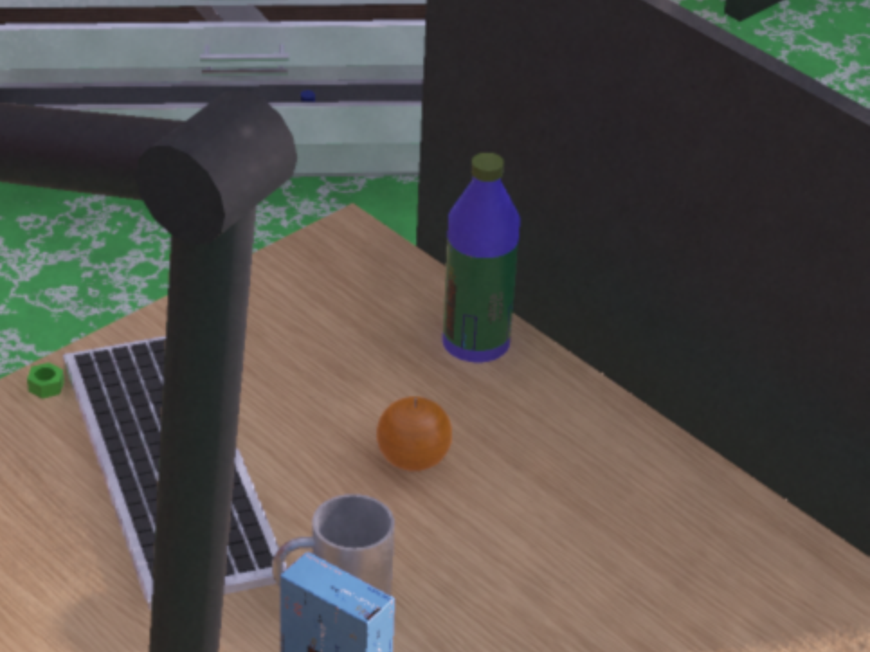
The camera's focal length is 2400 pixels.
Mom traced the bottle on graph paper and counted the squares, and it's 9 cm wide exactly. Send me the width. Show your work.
Real size = 9.0 cm (your figure)
No estimate is needed, so the answer is 9.0 cm.
